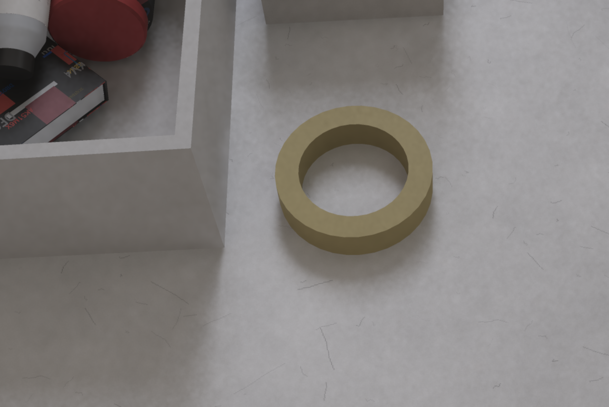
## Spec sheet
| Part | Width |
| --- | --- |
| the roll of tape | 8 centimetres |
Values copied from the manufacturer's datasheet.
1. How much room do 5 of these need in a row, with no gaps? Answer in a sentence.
It works out to 40 centimetres.
